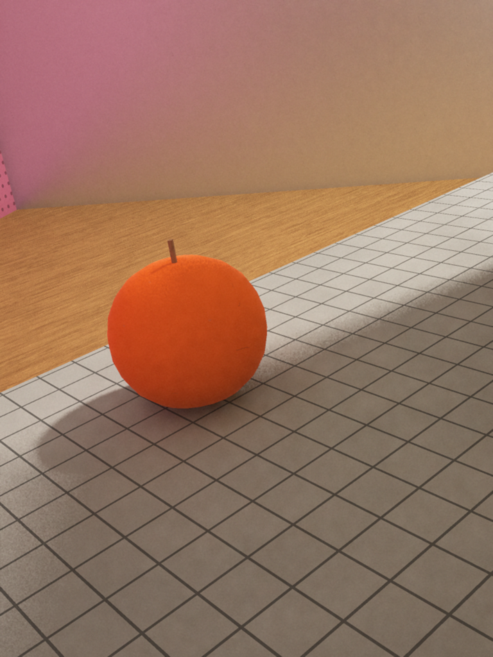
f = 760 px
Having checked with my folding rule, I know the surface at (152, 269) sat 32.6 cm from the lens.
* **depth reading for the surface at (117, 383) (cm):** 37.6
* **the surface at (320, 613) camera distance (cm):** 22.1
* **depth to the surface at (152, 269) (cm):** 32.6
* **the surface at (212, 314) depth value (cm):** 30.8
